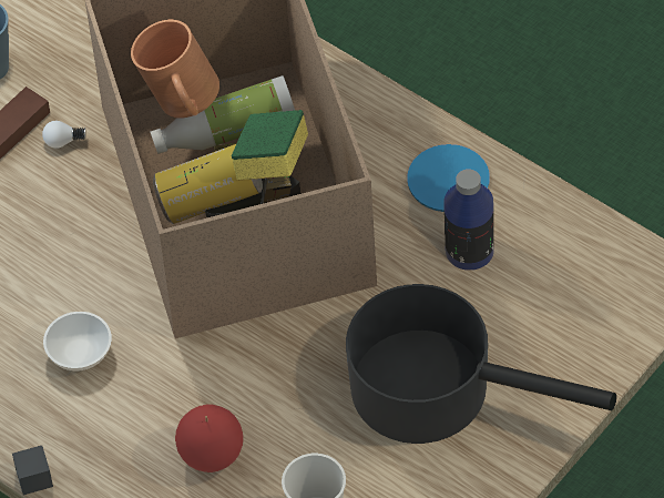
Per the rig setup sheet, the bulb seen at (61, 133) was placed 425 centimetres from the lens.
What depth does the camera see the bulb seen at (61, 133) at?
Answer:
425 centimetres from the camera.
